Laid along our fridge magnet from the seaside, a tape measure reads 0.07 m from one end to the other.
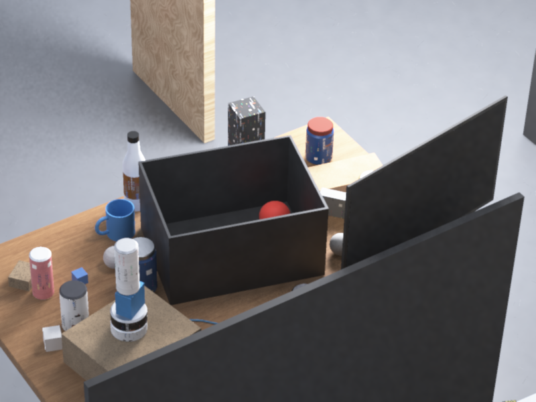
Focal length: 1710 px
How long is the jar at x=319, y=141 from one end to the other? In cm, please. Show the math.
Depth ≈ 458.5 cm
Opposite edges: (318, 164), (321, 117)
Apparent size = √((321 - 318)² + (164 - 117)²) = 47 px
Real size = depth × apparent size / focal length = 458.5 × 47 / 1710 = 12.6 cm
